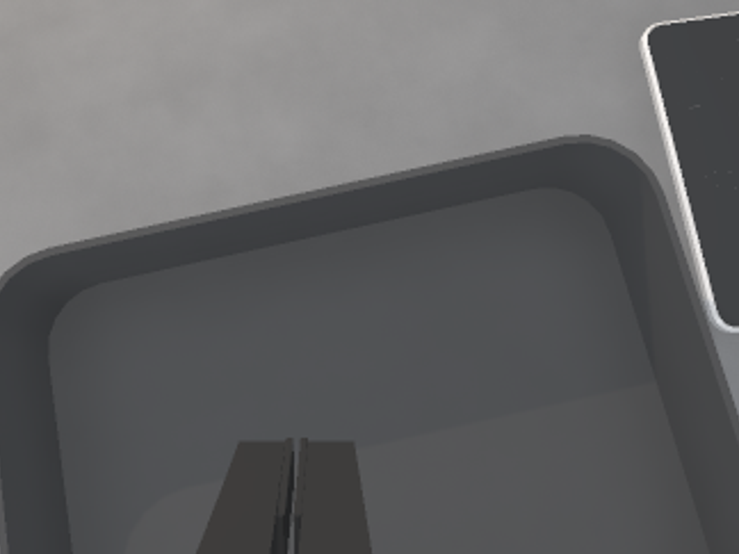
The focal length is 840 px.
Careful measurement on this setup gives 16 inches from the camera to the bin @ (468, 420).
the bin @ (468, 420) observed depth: 16 inches
